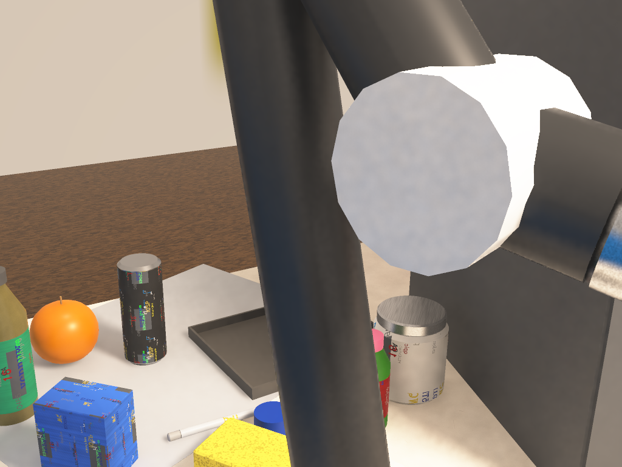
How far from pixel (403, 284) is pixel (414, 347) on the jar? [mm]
The vector from pixel (414, 347) on the jar to pixel (403, 284) has a length of 354 mm.
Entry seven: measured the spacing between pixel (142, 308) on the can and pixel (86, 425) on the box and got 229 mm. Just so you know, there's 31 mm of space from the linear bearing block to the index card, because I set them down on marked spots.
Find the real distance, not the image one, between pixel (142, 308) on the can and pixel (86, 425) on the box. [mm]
Going straight from pixel (142, 308) on the can to pixel (86, 425) on the box covers 229 mm.
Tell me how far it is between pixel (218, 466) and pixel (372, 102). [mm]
Pixel (218, 466) and pixel (372, 102) are 497 mm apart.
